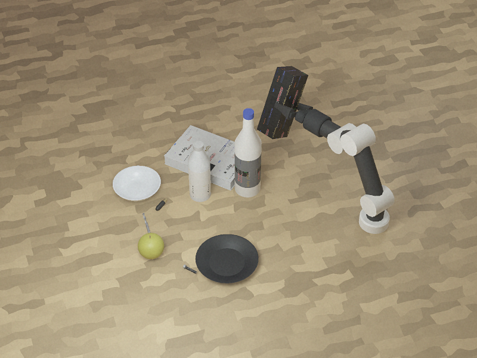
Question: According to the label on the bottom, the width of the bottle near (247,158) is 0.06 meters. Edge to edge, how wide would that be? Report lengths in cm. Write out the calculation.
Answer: Real size ~ 6.0 cm (given)
Answer: 6.0 cm
